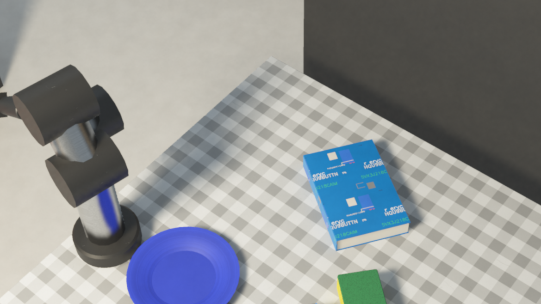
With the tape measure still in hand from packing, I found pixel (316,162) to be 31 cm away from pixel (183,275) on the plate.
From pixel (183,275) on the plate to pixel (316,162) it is 31 cm.
